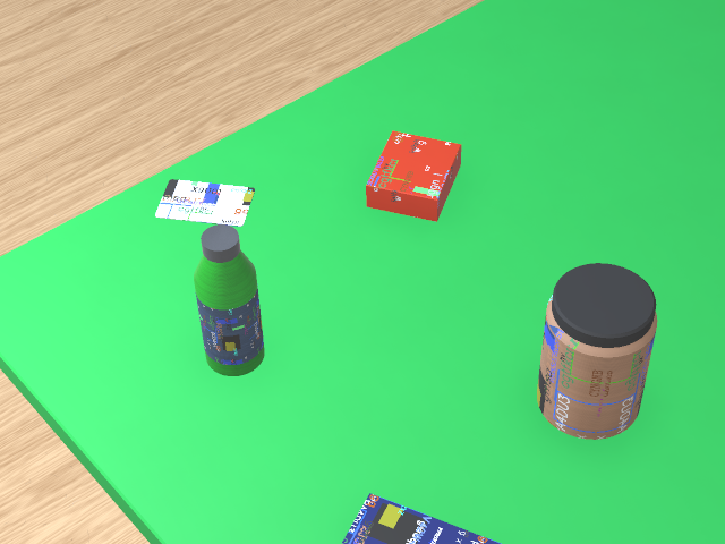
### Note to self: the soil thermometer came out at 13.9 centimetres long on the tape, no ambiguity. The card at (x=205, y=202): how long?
8.5 centimetres

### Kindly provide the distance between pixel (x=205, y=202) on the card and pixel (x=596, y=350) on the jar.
44.8 centimetres

